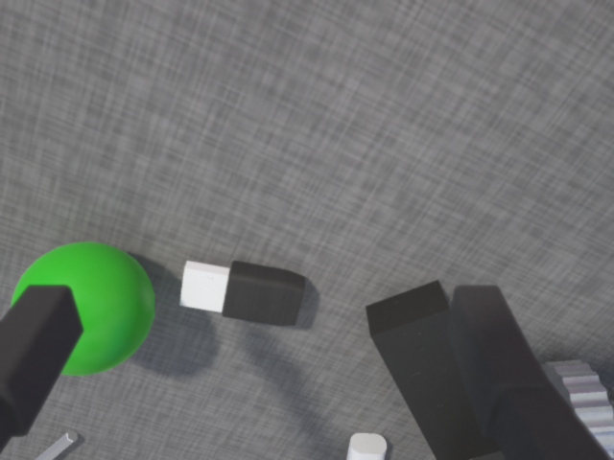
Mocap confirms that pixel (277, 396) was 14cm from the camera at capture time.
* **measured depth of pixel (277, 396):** 14cm
